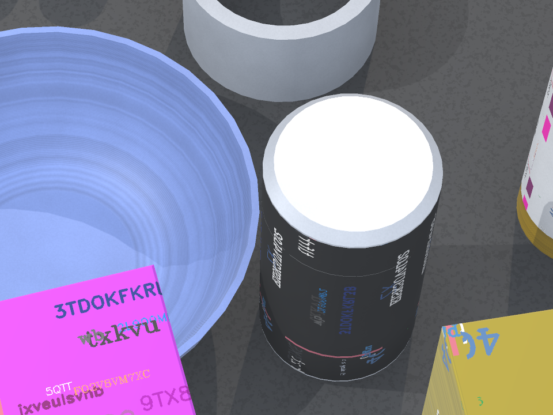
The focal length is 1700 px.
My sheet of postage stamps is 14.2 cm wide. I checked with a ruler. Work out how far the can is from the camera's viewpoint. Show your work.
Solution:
True span: about 6.4 cm
Opposite edges: (261, 235), (431, 239)
Span in pixels = sqrt((431 - 261)^2 + (239 - 235)^2) = 170 px
Distance from the camera = focal length * true span / span in pixels = 1700 * 6.4 / 170 = 64.0 cm
